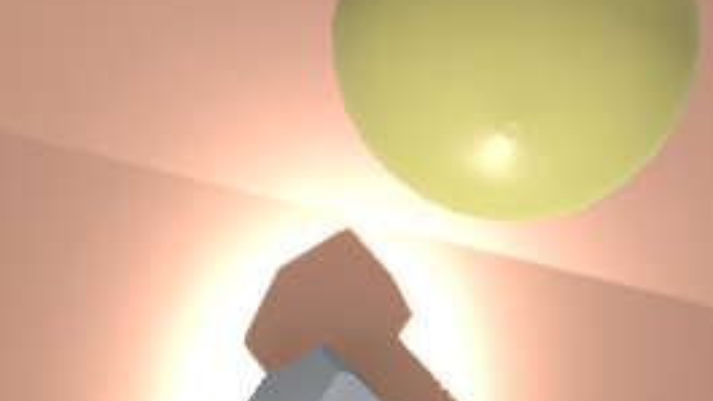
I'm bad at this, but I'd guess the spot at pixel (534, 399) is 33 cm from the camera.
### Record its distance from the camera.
27.8 cm.

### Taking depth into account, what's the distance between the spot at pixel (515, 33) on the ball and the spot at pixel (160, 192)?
10.7 cm.

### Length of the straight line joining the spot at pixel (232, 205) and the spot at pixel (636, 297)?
8.5 cm.

